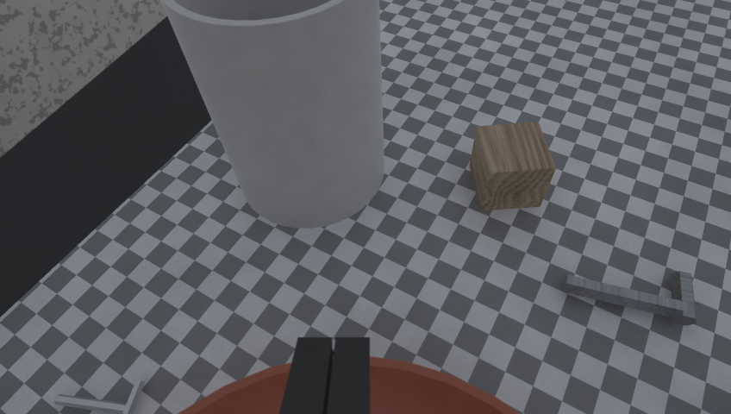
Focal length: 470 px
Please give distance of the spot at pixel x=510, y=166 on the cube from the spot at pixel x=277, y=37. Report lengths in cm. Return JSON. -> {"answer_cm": 11.9}
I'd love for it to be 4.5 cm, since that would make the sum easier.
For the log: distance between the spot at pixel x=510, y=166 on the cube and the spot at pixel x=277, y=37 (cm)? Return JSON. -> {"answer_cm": 11.9}
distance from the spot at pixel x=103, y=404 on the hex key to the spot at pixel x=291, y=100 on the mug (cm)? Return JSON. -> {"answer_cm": 14}
